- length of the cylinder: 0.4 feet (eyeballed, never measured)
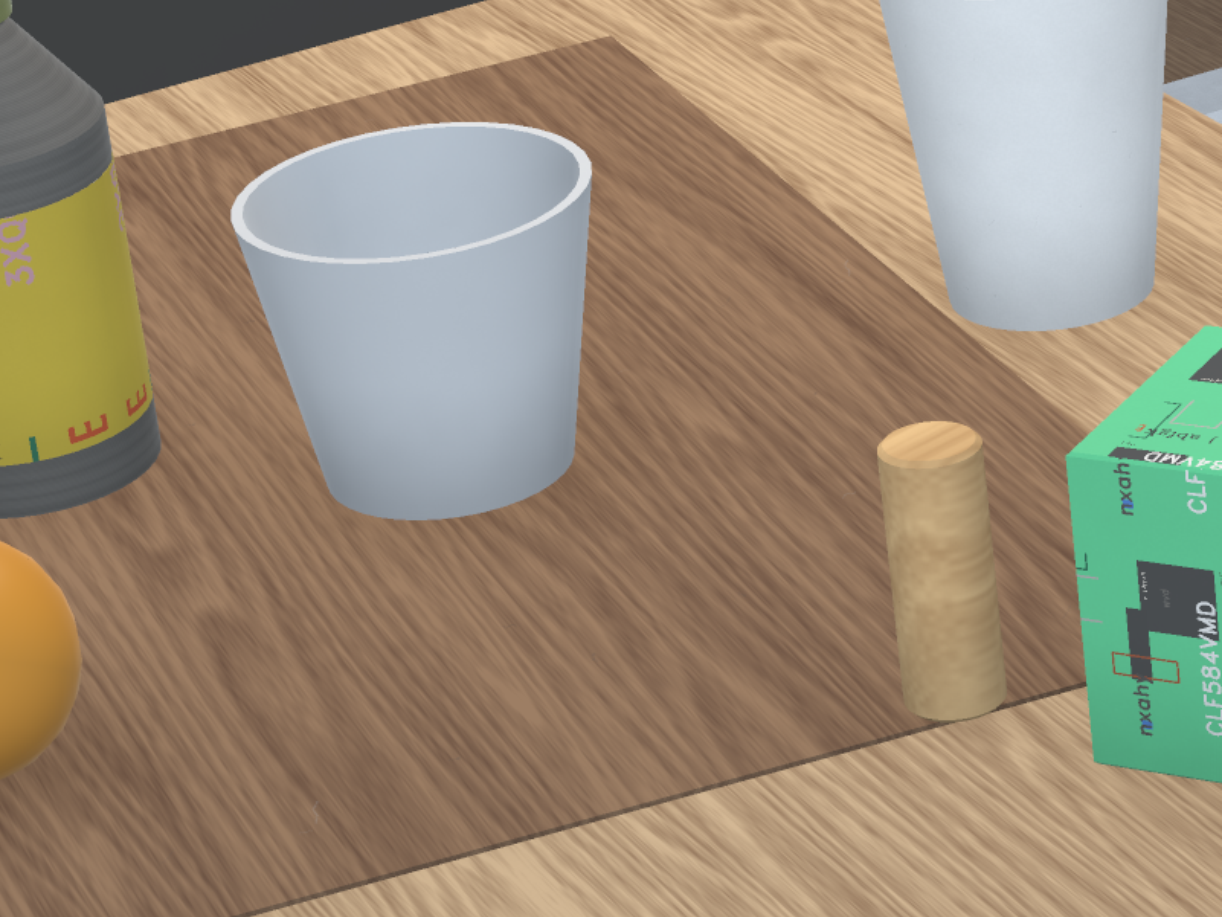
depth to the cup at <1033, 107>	4.6 feet
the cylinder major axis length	0.2 feet
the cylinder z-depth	4.1 feet
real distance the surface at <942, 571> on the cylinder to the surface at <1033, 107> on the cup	0.7 feet
